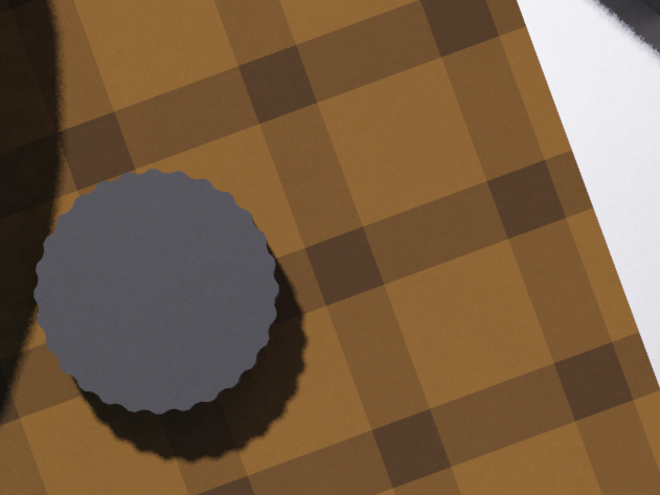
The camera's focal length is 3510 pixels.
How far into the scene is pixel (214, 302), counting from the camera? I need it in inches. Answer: The z-distance from the camera to pixel (214, 302) is 22.1 inches.
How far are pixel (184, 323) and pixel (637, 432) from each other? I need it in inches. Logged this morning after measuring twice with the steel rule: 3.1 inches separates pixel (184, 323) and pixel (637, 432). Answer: The vector from pixel (184, 323) to pixel (637, 432) has a length of 3.1 inches.
